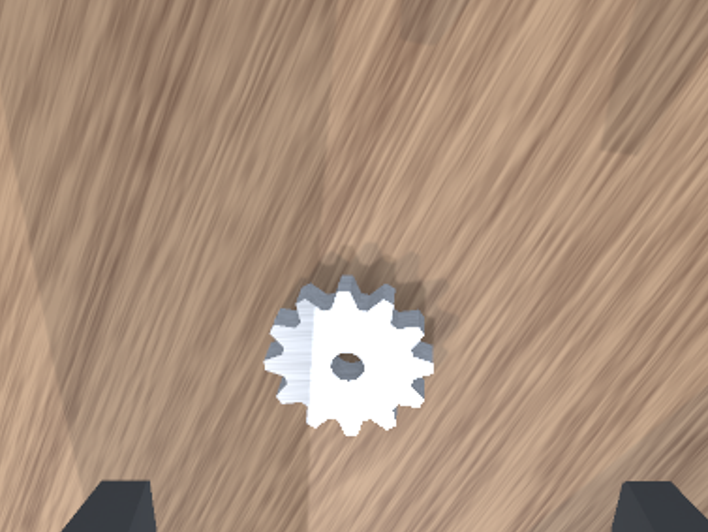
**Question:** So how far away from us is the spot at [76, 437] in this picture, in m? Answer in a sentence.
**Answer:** Relative to the camera, the spot at [76, 437] sits at a depth of 0.217 metres.

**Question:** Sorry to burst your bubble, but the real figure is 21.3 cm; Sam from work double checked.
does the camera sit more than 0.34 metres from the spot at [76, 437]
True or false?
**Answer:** False

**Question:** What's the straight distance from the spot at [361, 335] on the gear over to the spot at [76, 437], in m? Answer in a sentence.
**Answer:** Going straight from the spot at [361, 335] on the gear to the spot at [76, 437] covers 0.096 metres.

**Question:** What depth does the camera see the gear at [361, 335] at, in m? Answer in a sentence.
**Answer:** The range from the camera to the gear at [361, 335] is 0.179 metres.

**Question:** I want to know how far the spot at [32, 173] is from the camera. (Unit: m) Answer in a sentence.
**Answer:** The distance between the lens and the spot at [32, 173] is 0.179 metres.

